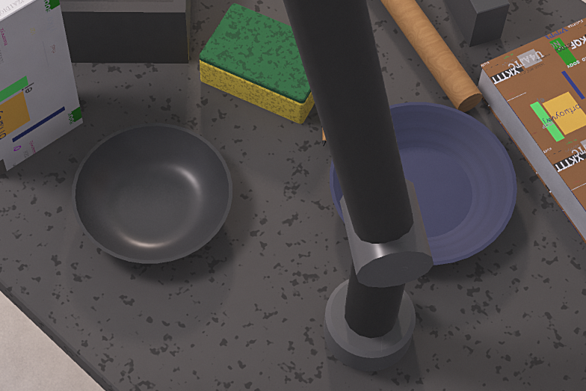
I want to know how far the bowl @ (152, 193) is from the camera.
113.8 cm

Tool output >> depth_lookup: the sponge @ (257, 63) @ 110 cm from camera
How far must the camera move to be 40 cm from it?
70 cm

